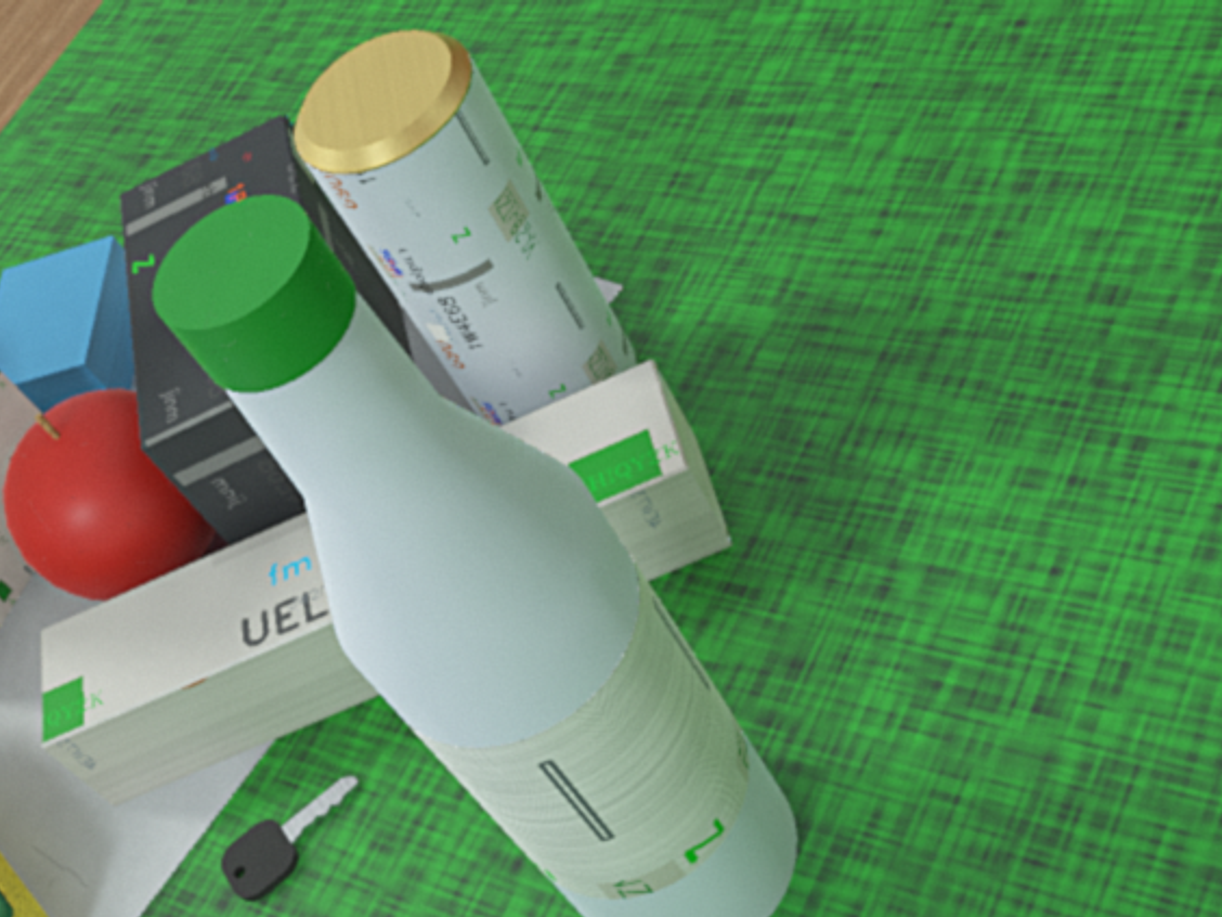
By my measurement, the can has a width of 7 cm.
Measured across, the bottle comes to 8 cm.
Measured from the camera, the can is 69 cm away.
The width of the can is 7 cm.
